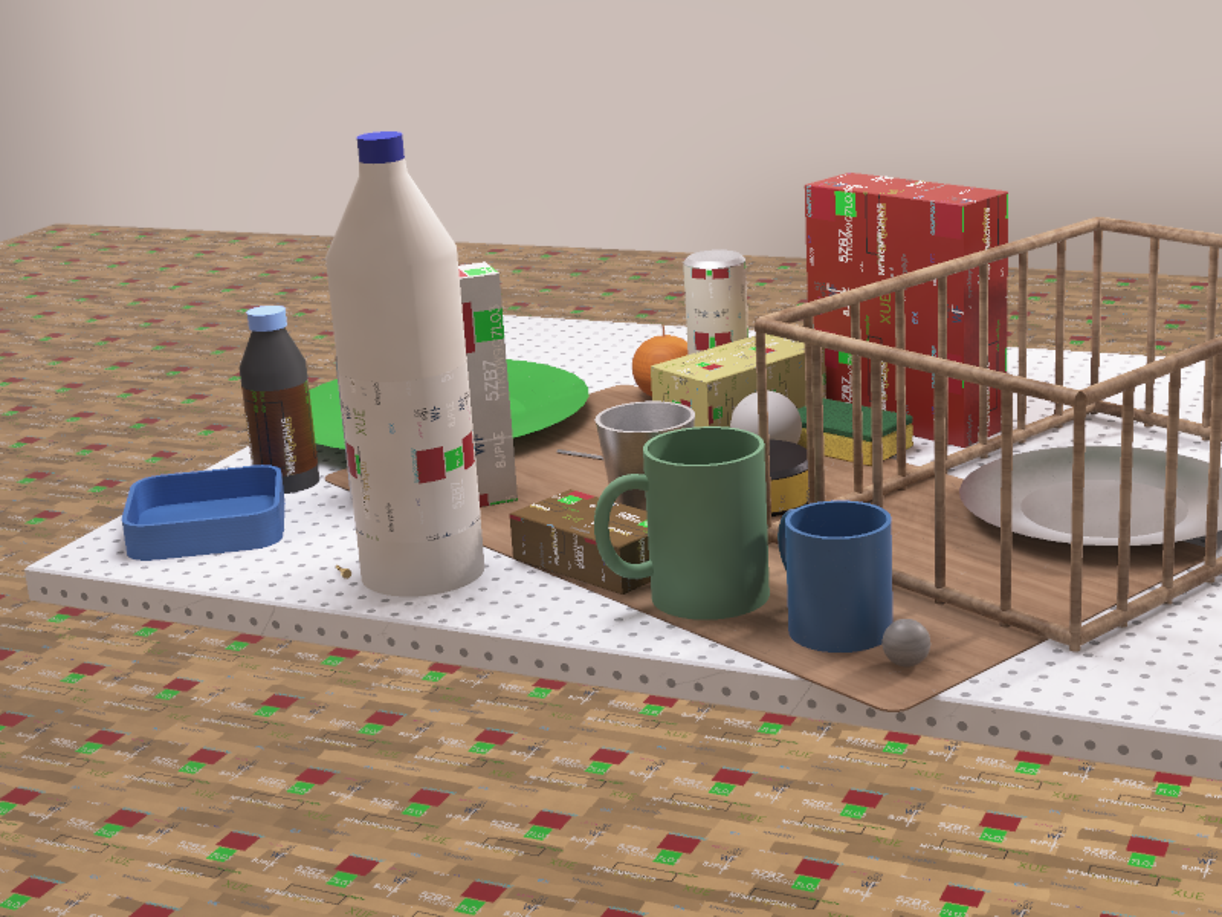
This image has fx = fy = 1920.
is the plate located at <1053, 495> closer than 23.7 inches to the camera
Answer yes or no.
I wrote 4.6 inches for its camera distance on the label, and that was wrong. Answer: no
